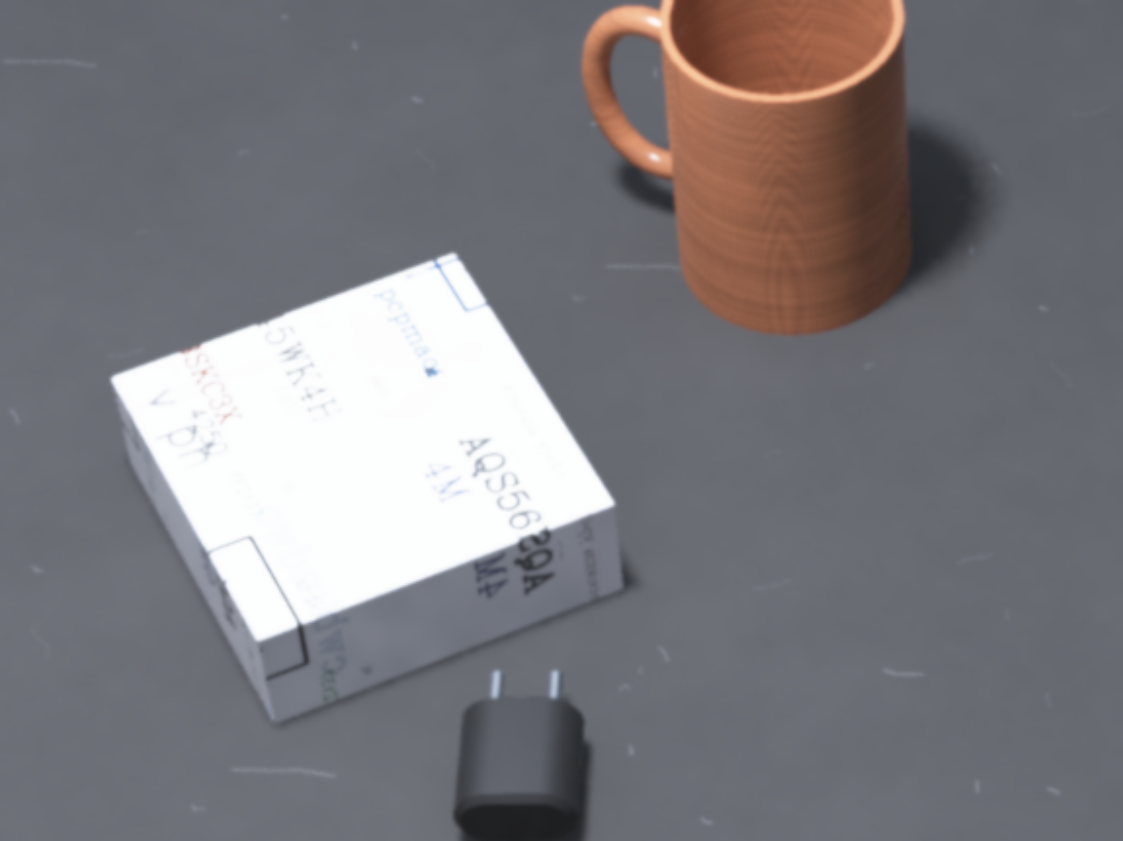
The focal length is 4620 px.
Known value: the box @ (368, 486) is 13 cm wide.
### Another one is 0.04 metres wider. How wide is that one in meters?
0.17 metres.

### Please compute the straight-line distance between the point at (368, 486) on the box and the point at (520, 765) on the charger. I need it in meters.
0.12 metres.

